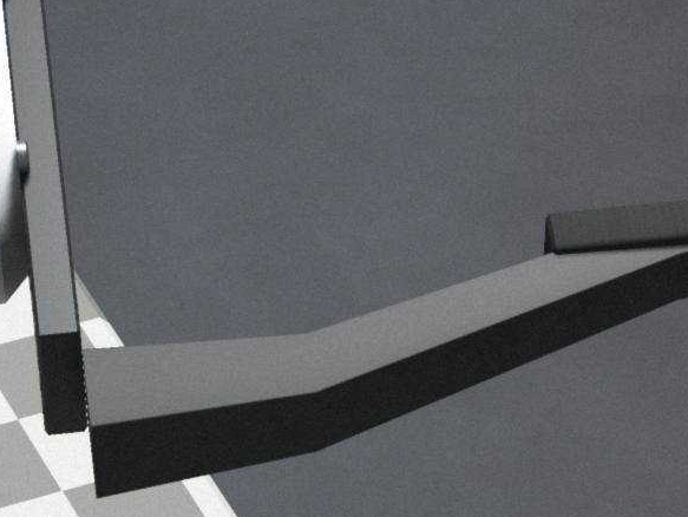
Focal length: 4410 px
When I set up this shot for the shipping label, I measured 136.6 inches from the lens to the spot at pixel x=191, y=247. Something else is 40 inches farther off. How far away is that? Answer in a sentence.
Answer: It works out to 176.6 inches.
